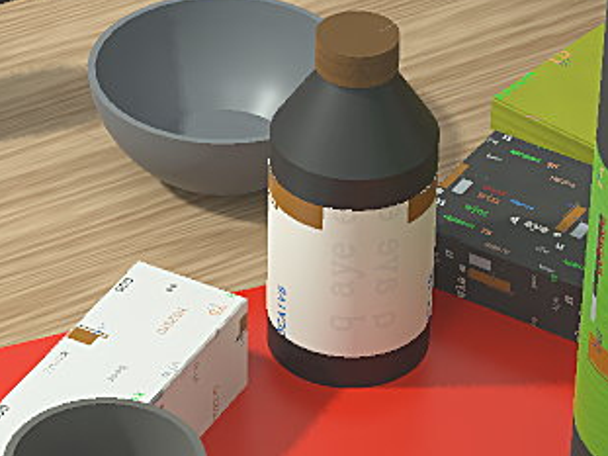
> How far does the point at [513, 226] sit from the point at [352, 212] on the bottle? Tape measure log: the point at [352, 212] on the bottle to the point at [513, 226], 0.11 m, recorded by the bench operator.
0.11 m.
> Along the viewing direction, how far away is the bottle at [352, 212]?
1.3 m.
